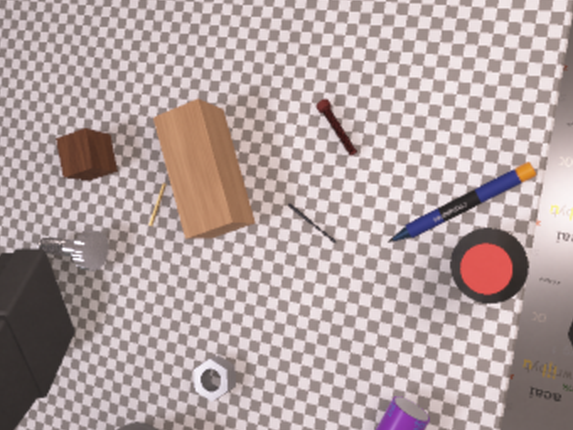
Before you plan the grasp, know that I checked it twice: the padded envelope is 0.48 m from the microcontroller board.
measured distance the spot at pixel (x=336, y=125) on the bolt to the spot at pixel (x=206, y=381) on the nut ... 0.26 m.
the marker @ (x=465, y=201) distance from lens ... 0.46 m.
